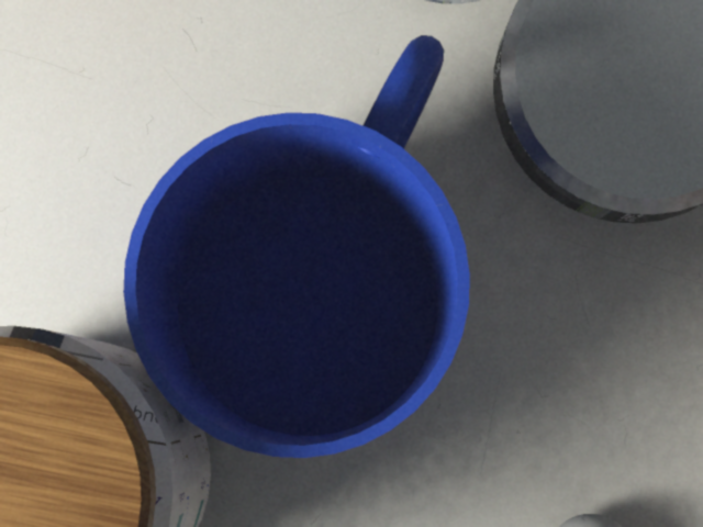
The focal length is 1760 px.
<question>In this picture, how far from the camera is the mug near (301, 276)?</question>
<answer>53.8 cm</answer>
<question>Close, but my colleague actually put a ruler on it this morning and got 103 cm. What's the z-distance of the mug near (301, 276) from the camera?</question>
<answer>103 cm</answer>
